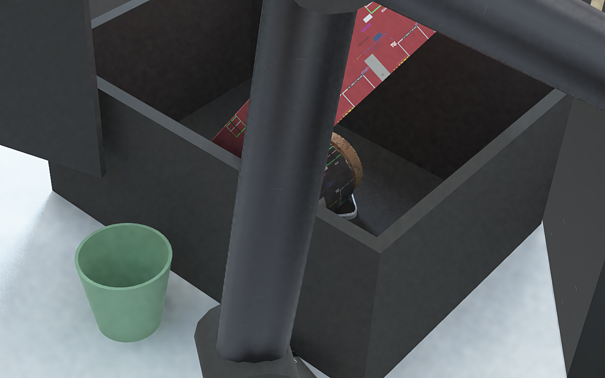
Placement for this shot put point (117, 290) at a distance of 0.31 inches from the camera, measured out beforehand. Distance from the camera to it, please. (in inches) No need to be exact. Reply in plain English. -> About 34 inches, going by the photo. Is 0.31 inches a typo?
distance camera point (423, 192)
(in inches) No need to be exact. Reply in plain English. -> I'd say 43 inches.
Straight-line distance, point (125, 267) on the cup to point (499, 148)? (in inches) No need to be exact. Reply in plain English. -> Close to 14 inches.
